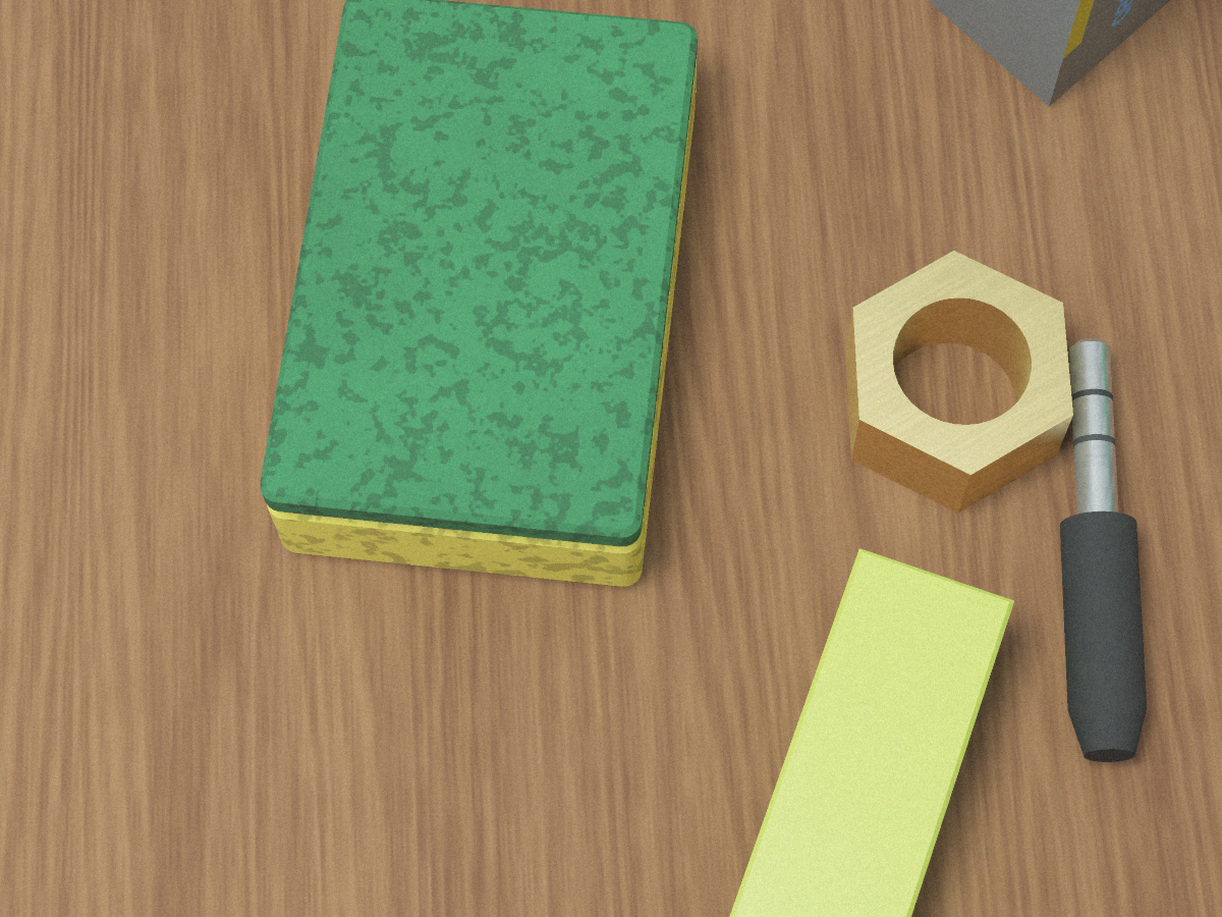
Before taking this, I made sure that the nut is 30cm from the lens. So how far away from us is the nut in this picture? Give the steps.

Distance = 30.0 cm (as stated)
There's nothing to calculate: the depth is 30.0 cm.
